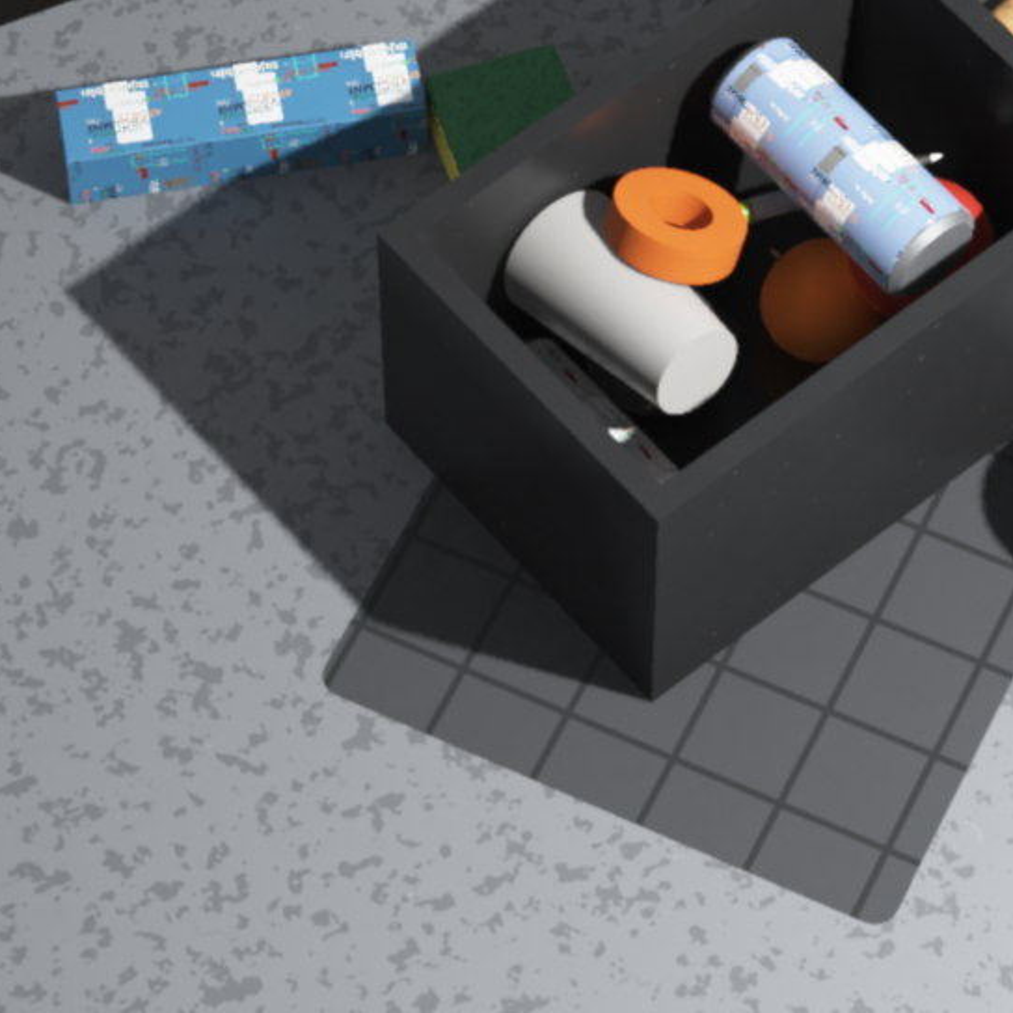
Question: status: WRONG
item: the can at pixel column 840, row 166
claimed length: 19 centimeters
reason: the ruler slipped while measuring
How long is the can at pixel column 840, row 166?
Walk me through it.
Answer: Depth ≈ 260.7 cm
Edges: (733, 62), (947, 270)
Size in pixels = √((947 − 733)² + (270 − 62)²) = 298 px
Focal length ≈ 5580 px
Actual size = depth × size in pixels / focal length = 260.7 × 298 / 5580 = 13.9 cm
